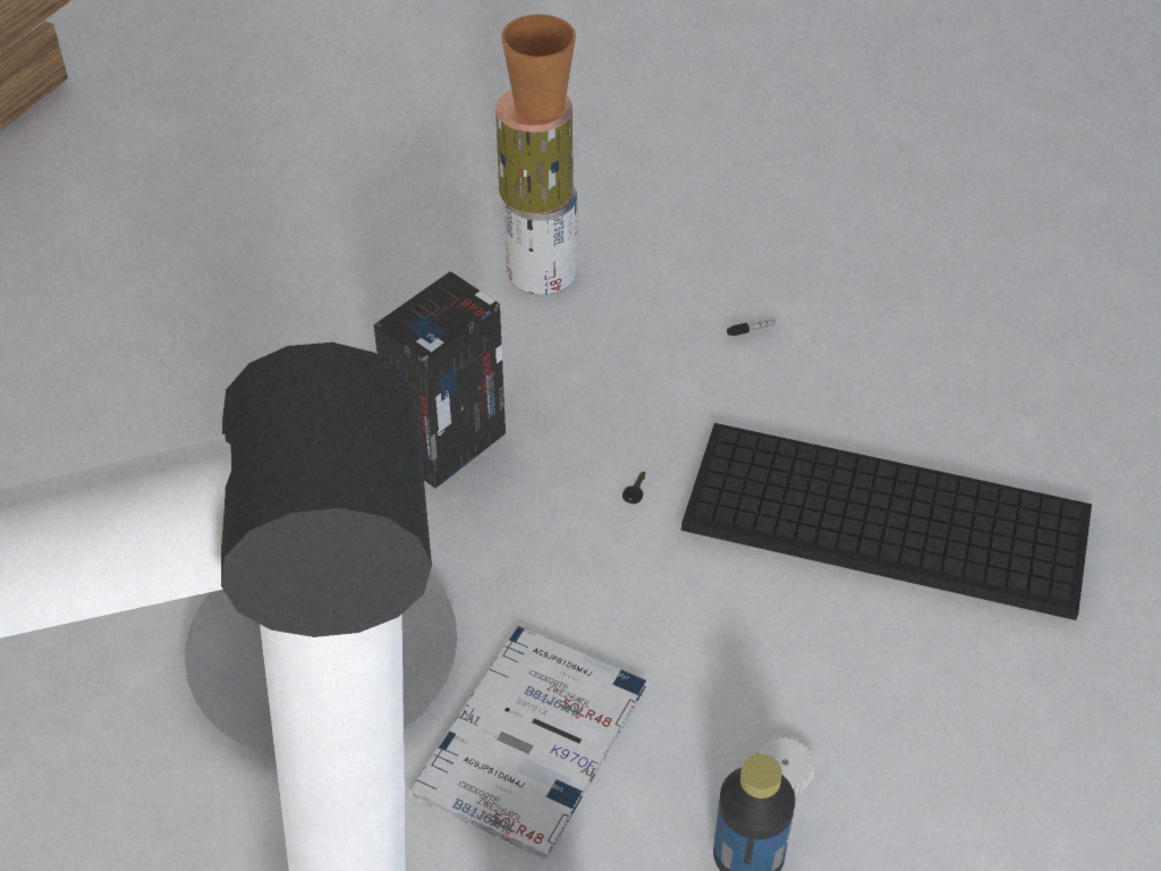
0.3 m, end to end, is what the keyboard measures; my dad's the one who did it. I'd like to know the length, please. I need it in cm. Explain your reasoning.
Physical size = 30.0 cm, as given
No estimate is needed, so the answer is 30.0 cm.
